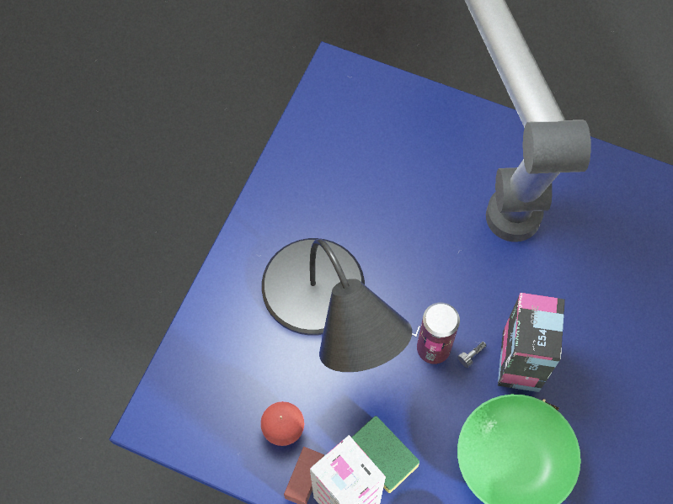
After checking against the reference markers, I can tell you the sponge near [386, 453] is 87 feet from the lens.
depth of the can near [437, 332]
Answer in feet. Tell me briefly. Looks like 4.5 feet.
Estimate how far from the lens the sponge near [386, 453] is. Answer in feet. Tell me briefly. About 4.7 feet, going by the photo. Is 87 feet a typo?
